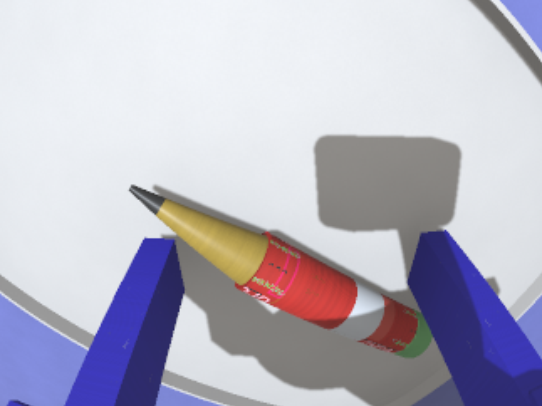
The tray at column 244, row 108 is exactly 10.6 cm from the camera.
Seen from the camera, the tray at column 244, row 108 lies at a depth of 10.6 cm.
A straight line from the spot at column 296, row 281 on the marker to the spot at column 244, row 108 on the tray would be 6.2 cm long.
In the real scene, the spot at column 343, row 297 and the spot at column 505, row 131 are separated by 9.6 cm, point to point.
